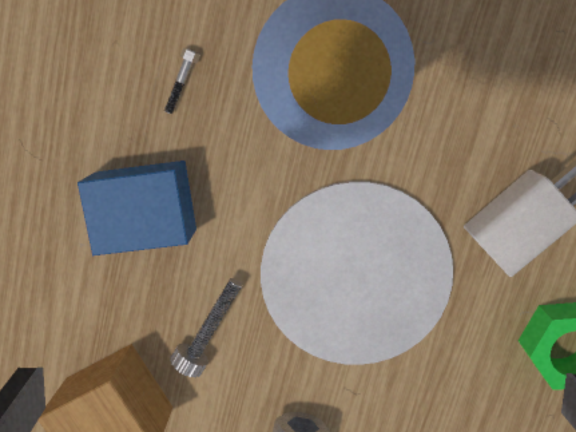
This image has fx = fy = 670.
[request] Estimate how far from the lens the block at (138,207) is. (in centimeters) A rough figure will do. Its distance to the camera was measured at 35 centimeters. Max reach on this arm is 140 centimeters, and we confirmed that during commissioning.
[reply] 35 centimeters
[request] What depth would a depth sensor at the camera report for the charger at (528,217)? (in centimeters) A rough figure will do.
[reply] about 35 centimeters
